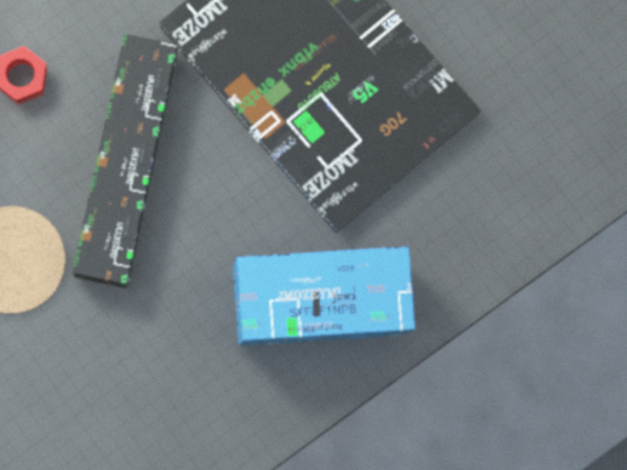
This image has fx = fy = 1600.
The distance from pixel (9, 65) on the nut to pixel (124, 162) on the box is 0.13 metres.
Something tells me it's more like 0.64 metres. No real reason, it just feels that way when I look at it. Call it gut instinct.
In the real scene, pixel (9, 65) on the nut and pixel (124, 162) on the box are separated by 0.13 metres, point to point.
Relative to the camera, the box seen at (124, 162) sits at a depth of 1.27 metres.
